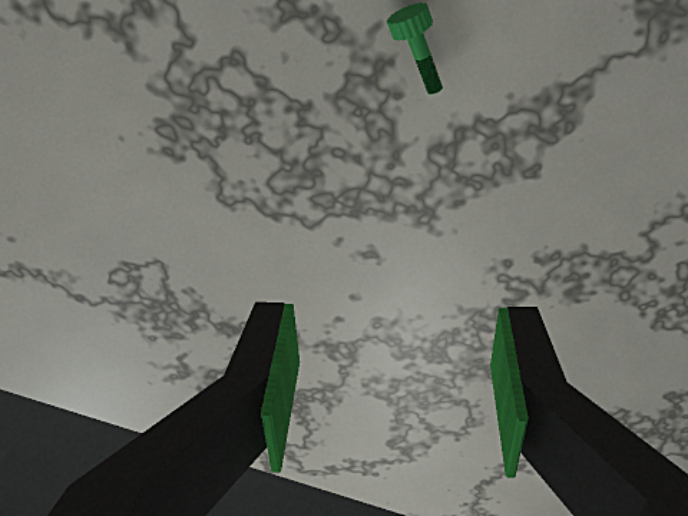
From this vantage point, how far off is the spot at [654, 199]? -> around 6.7in
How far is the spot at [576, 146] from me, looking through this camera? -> around 6.4in
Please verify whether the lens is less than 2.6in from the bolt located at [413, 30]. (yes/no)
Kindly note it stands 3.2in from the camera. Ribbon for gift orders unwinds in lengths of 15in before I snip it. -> no
